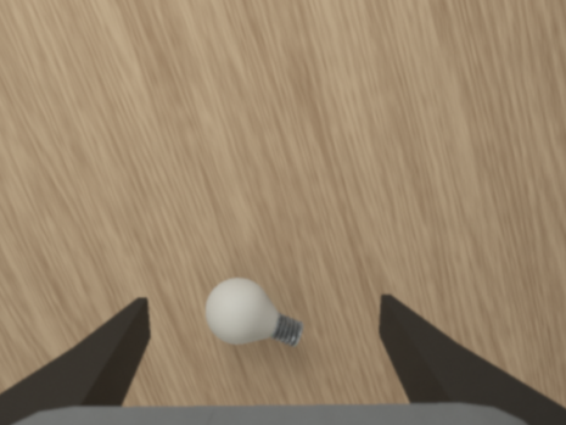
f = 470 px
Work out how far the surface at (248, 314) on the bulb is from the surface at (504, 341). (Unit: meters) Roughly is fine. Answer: 0.17
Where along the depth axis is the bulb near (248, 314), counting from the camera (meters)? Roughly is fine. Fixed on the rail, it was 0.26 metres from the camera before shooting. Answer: 0.26
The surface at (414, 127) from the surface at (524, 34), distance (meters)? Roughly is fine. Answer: 0.07
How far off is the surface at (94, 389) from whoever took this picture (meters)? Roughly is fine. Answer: 0.11
